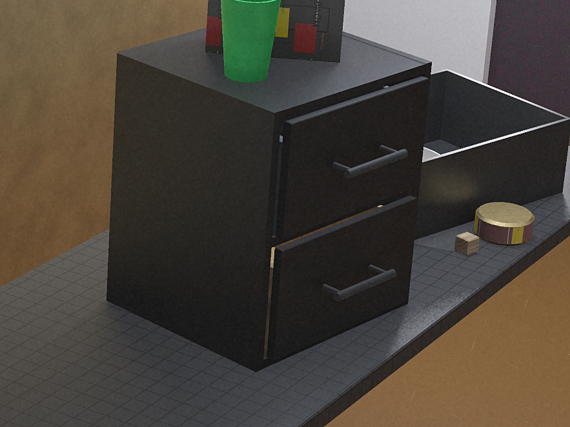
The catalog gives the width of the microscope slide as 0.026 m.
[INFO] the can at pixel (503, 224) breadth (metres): 0.08
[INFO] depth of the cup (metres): 2.61
